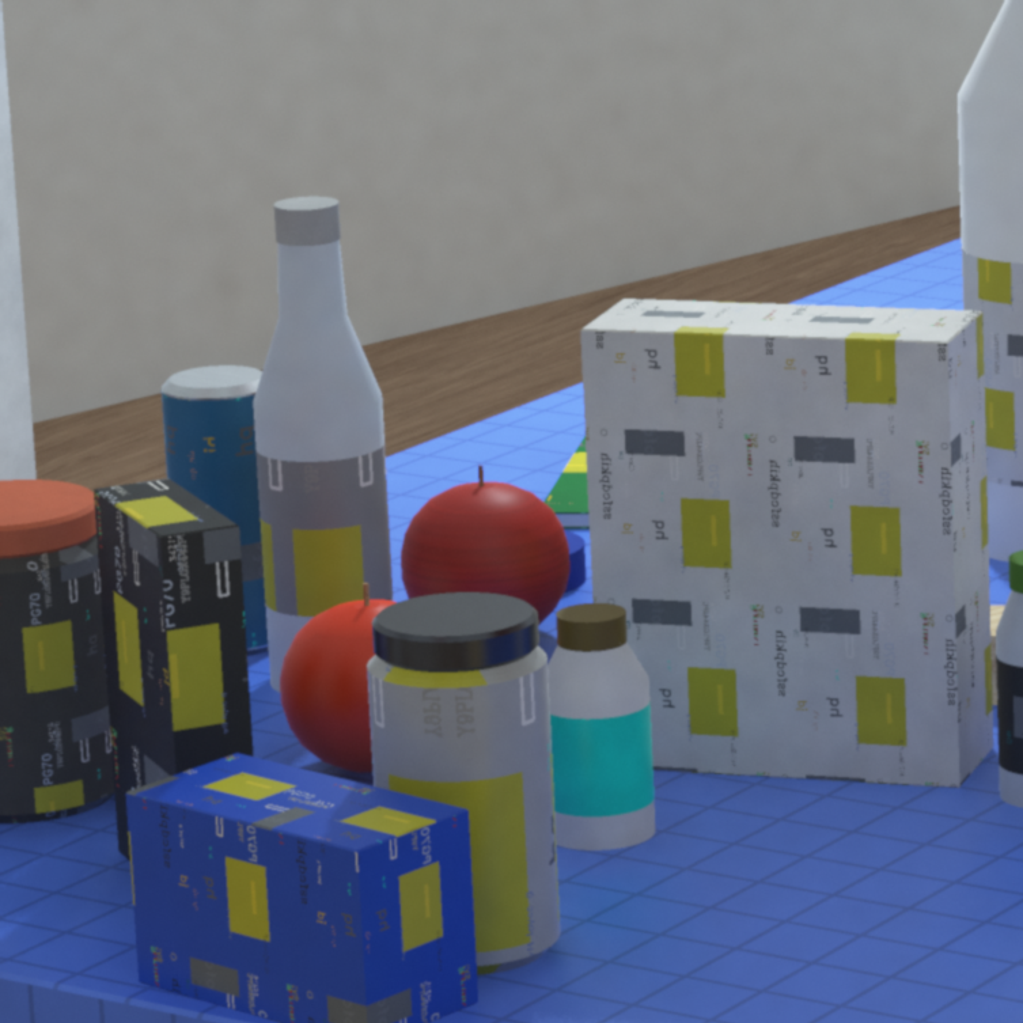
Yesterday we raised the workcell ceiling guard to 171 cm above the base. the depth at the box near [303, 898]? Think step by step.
Actual size: about 10.1 cm
Edges: (272, 1019), (331, 775)
Apparent size = sqrt((331 - 272)^2 + (1019 - 775)^2) = 251 px
Focal length: about 5540 px
Distance = focal length * actual size / apparent size = 5540 * 10.1 / 251 = 222.9 cm
